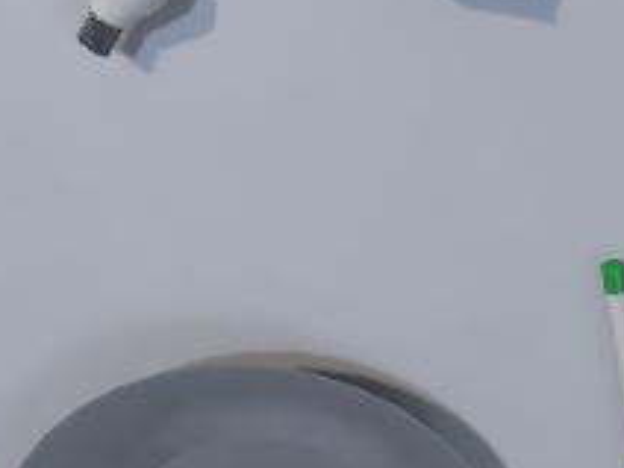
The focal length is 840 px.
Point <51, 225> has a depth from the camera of 33.8cm.
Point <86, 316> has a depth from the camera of 35.1cm.
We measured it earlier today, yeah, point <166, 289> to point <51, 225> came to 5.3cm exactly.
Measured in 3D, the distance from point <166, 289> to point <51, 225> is 5.3cm.
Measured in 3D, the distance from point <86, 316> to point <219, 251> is 6.8cm.
